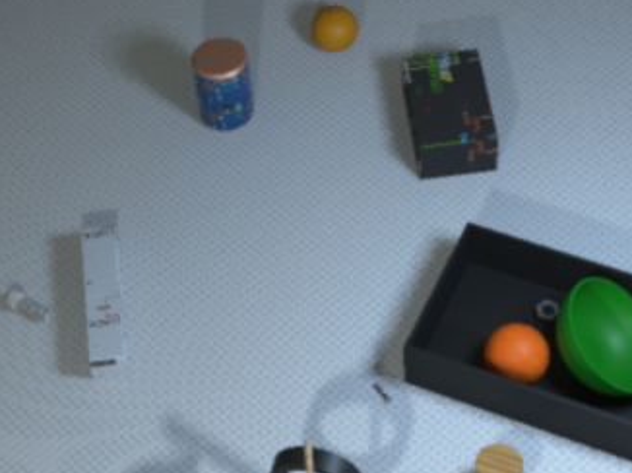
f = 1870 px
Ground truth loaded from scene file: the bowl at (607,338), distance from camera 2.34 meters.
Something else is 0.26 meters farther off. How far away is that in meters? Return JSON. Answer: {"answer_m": 2.6}
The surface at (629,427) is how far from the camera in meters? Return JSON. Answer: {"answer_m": 2.19}
